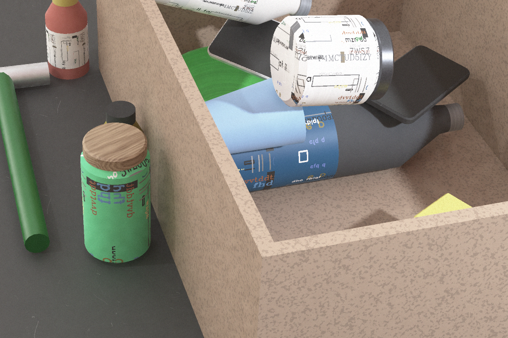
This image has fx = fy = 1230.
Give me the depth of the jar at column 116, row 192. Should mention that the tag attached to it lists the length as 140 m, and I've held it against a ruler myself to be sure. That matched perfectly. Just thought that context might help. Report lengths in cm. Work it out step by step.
140 m can't be right, so I'll go by the picture.
Physical size: about 14.0 cm
Edges: (115, 122), (116, 263)
Size in pixels = sqrt((116 - 115)^2 + (263 - 122)^2) = 141 px
Depth = focal length * physical size / size in pixels = 1230 * 14.0 / 141 = 122.1 cm
